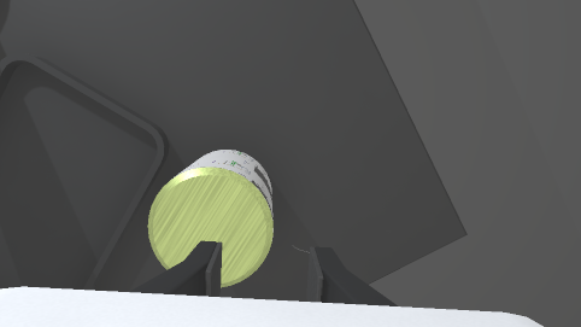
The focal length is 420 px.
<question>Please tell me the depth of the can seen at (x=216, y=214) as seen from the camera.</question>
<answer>It's 24 centimetres away.</answer>
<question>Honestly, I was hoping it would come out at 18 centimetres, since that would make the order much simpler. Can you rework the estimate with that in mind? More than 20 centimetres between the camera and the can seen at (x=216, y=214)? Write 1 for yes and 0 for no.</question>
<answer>1</answer>
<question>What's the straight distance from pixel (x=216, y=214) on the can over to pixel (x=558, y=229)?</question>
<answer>Approximately 144 centimetres.</answer>
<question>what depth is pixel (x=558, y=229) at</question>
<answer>Pixel (x=558, y=229) sits about 137 centimetres away.</answer>
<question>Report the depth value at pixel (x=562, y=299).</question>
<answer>The camera is 140 centimetres from pixel (x=562, y=299).</answer>
